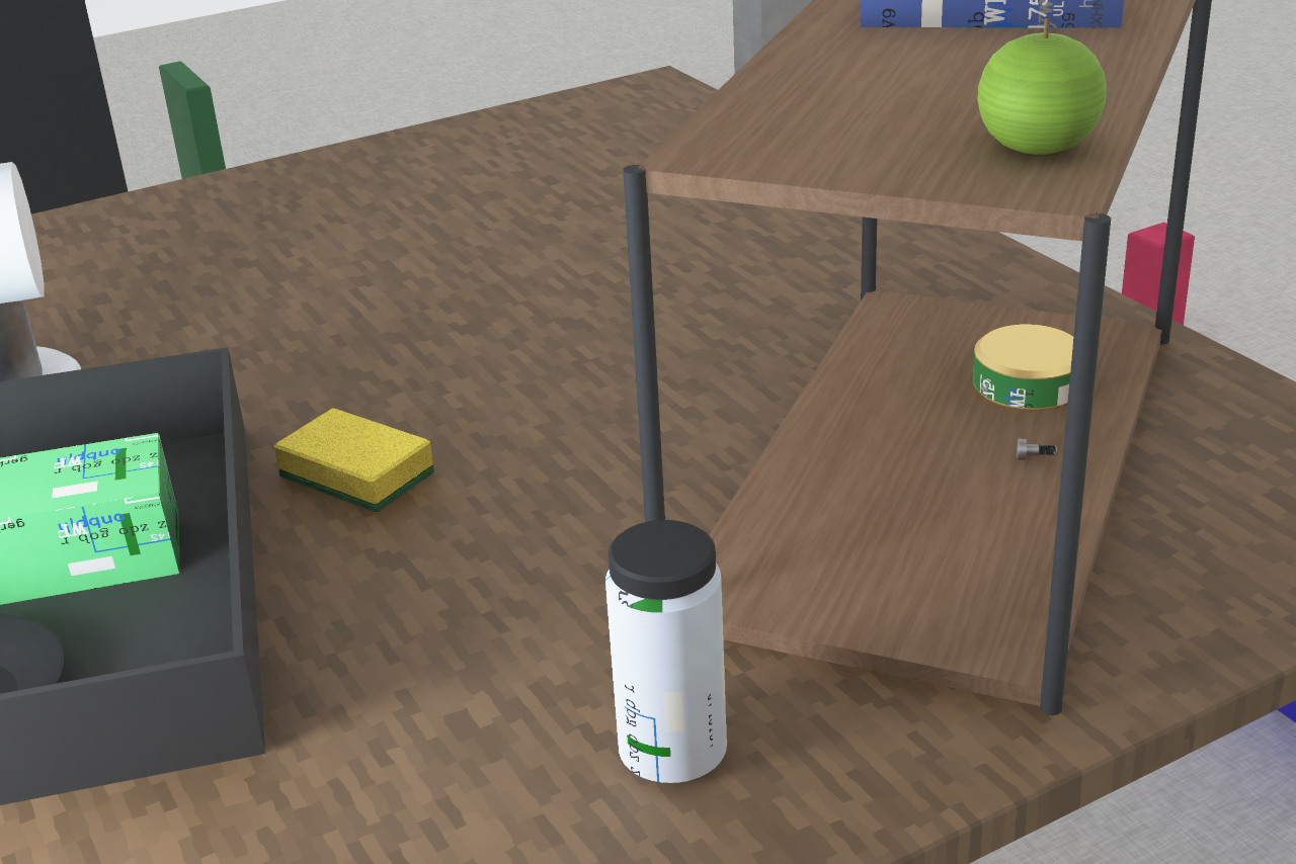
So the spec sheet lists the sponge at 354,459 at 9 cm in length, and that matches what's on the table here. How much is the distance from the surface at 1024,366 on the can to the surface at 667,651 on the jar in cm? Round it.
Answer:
40 cm
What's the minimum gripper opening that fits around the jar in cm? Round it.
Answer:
5 cm
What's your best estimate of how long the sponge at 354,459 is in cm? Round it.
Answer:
9 cm
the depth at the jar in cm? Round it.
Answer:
74 cm
